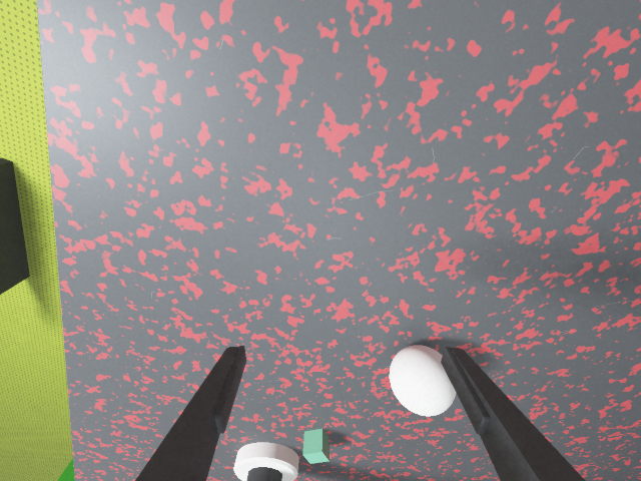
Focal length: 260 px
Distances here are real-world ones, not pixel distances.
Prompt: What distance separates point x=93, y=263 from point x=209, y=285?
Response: About 3.8 in.

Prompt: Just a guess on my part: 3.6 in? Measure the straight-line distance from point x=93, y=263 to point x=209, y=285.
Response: Somewhere around 3.8 in.

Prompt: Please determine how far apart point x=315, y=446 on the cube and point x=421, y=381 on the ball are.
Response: Somewhere around 7.9 in.

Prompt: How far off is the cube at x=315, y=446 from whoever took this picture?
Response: 12.9 in from the camera.

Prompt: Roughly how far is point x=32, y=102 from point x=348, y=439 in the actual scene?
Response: I get 55.8 in.

